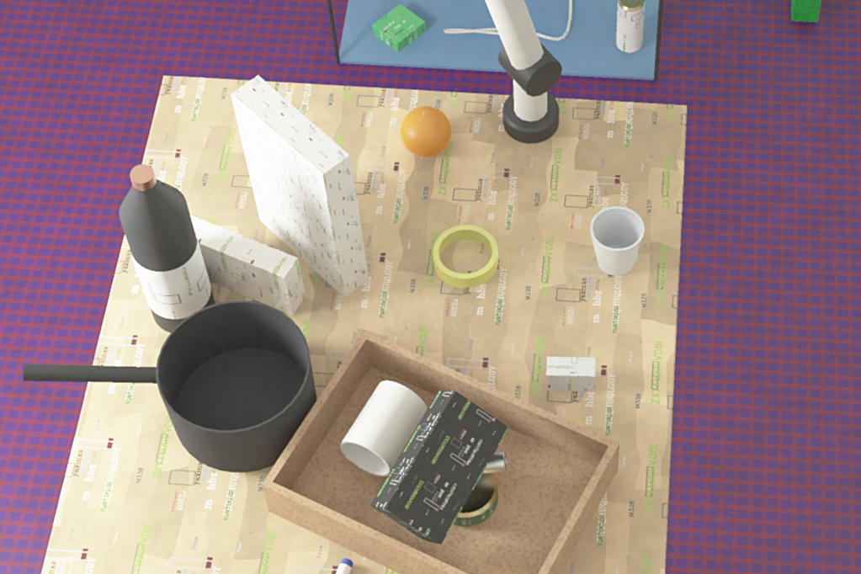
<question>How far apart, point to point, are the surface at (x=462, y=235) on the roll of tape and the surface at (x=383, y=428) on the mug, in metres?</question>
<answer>0.38 m</answer>
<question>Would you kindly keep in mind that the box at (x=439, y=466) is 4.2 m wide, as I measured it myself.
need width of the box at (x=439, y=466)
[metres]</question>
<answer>About 0.1 m, going by the photo. Is 4.2 m a typo?</answer>
